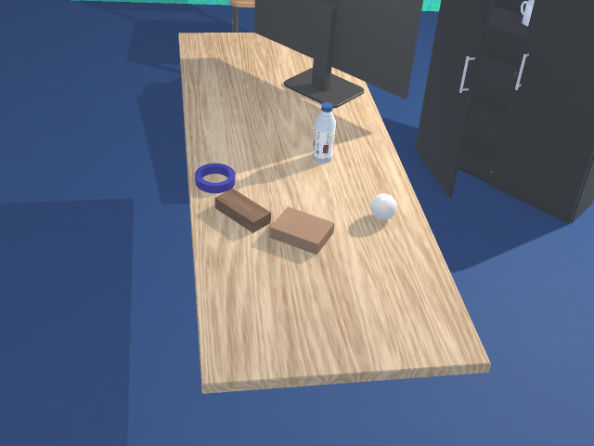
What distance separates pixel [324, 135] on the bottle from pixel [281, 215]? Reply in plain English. Estimated: 1 ft.
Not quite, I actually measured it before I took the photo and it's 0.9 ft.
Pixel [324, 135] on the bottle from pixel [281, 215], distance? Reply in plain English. 0.9 ft
